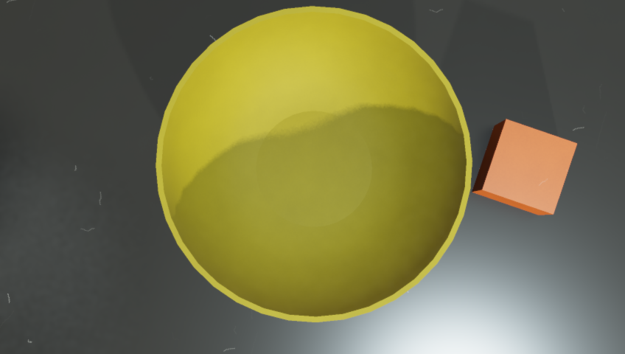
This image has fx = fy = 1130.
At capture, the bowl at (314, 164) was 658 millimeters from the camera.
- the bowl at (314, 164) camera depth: 658 millimeters
